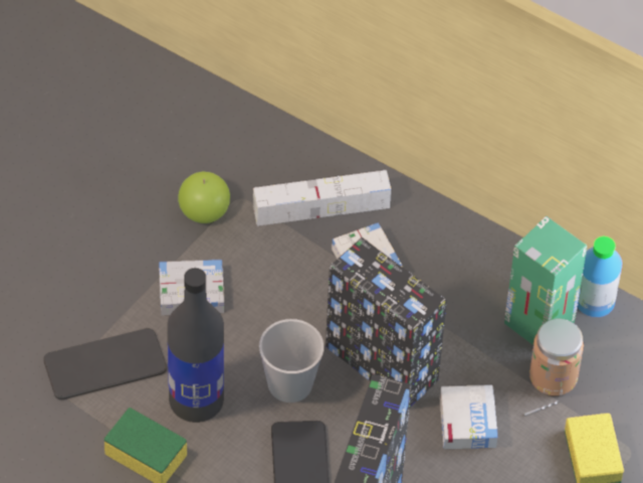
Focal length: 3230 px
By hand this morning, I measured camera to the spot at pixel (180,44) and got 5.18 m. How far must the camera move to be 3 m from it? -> 2.18 m
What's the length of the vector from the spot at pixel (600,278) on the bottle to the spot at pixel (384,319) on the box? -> Around 0.34 m
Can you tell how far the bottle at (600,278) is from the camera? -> Around 4.51 m
